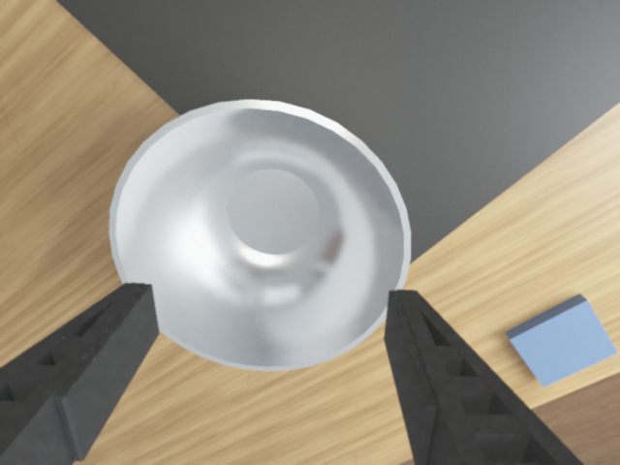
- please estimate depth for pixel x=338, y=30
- 0.188 meters, roughly.
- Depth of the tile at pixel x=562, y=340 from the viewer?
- The depth is 0.252 meters.
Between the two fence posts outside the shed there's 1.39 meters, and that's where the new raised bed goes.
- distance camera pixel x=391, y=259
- 0.19 meters.
